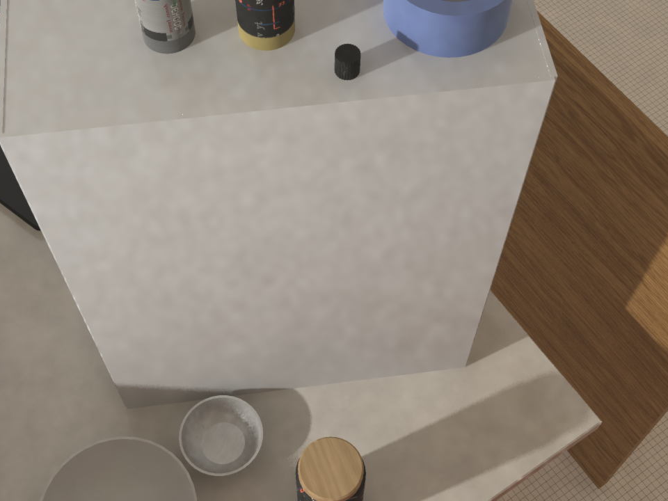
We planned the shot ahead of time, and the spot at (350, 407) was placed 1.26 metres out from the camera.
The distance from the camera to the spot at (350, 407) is 1.26 metres.
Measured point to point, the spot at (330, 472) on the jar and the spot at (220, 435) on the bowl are 0.22 metres apart.
